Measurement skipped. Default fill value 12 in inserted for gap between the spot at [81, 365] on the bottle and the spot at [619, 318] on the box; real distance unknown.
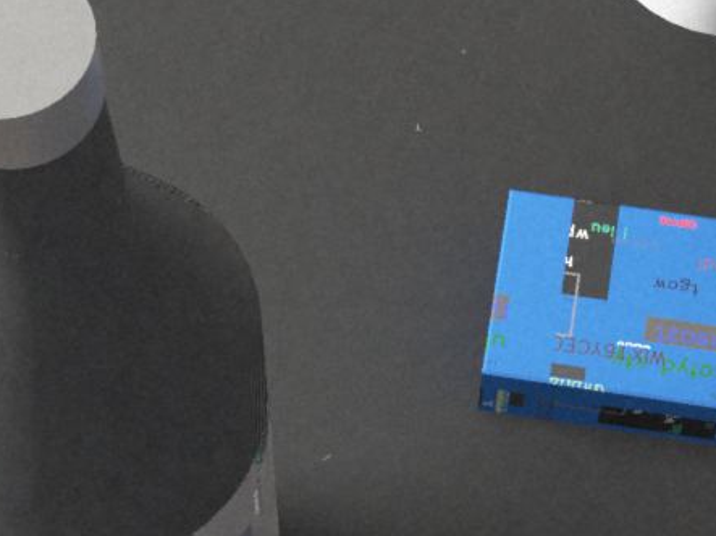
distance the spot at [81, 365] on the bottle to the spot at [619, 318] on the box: 10 in
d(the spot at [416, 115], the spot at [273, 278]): 3 in
